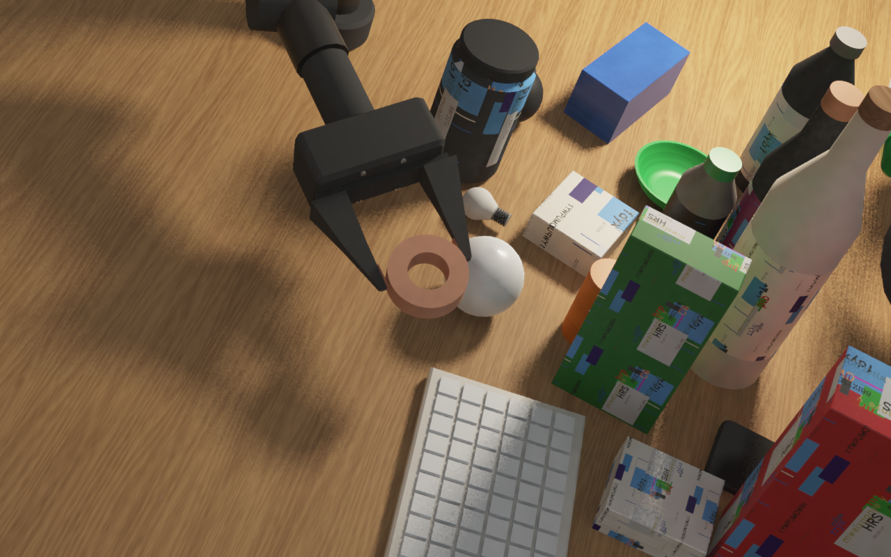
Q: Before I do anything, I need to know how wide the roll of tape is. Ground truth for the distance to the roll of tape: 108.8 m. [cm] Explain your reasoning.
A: 108.8 m can't be right, so I'll go by the picture.
Depth ≈ 108.8 cm
Edges: (387, 268), (466, 284)
Apparent size = √((466 − 387)² + (284 − 268)²) = 81 px
Focal length ≈ 1430 px
True size = depth × apparent size / focal length = 108.8 × 81 / 1430 = 6.2 cm
